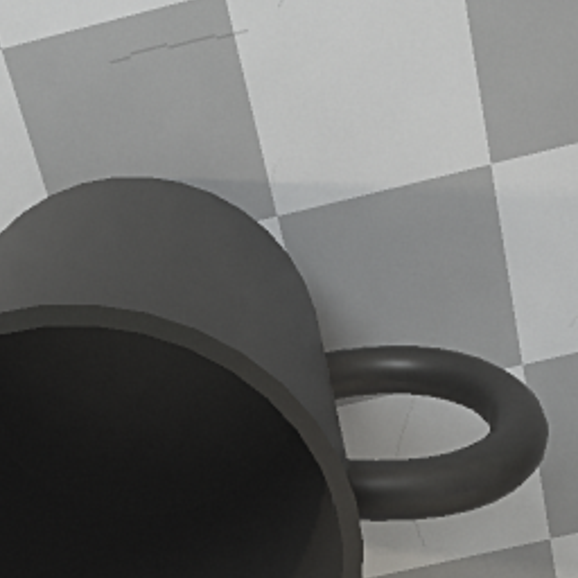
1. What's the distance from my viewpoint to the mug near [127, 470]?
Looks like 0.251 meters.
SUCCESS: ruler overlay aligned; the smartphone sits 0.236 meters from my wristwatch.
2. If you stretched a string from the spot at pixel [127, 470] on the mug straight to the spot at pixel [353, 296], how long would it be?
Straight line: 0.065 meters.
